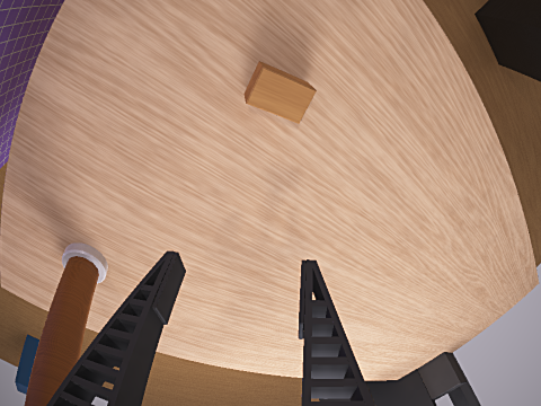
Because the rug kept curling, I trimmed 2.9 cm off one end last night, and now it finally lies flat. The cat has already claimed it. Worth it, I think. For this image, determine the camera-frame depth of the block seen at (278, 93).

30 cm

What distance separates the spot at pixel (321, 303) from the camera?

11.4 cm

